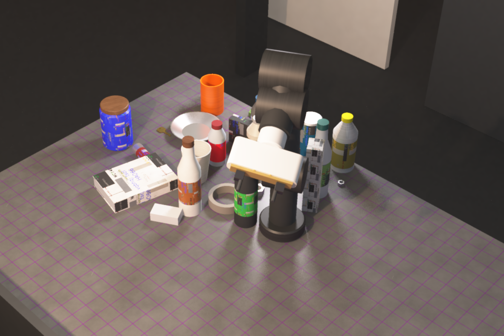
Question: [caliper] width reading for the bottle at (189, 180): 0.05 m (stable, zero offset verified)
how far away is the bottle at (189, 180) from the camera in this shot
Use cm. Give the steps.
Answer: Actual size ≈ 5.0 cm (from the question)
Edges: (177, 176), (201, 175)
Size in pixels = √((201 - 177)² + (176 - 175)²) = 24 px
Focal length ≈ 830 px
Depth = focal length × actual size / size in pixels = 830 × 5.0 / 24 = 172.9 cm
